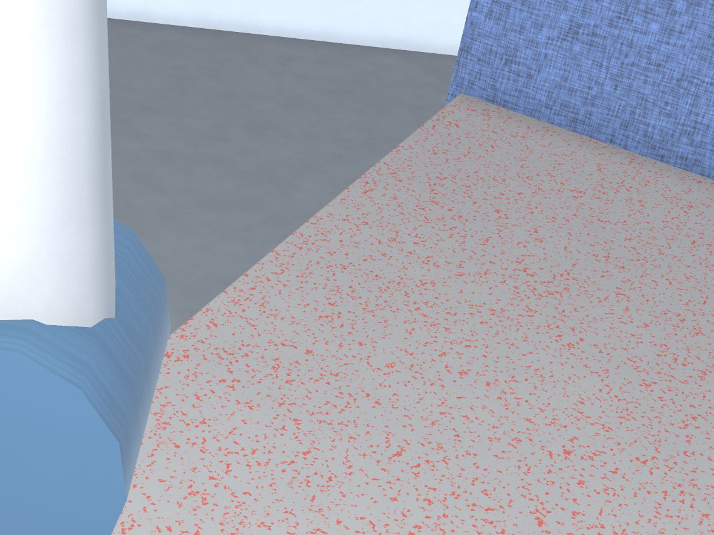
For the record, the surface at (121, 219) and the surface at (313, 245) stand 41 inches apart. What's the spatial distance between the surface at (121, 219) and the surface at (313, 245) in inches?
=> 41 inches
